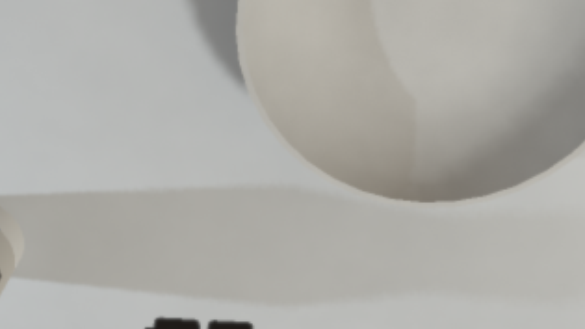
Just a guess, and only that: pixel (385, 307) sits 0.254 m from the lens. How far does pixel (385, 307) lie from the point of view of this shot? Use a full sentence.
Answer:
Seen from the camera, pixel (385, 307) lies at a depth of 0.463 m.
